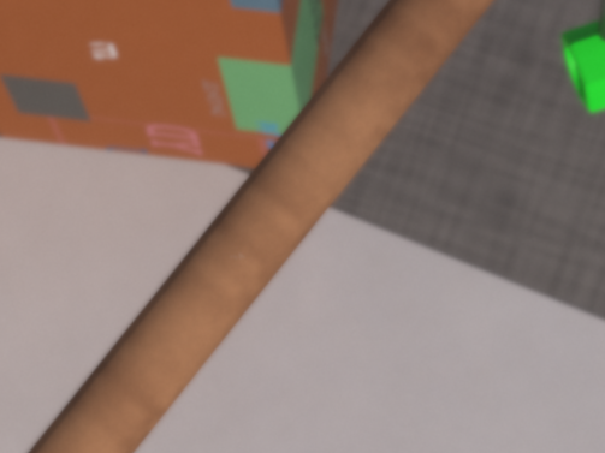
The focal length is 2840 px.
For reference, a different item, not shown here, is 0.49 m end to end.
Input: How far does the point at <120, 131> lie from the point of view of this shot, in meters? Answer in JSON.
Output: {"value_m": 0.505}
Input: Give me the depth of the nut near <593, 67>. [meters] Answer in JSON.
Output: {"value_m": 0.355}
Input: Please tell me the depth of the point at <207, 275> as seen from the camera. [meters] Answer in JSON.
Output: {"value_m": 0.27}
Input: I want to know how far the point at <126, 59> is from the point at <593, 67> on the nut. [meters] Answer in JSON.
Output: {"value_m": 0.128}
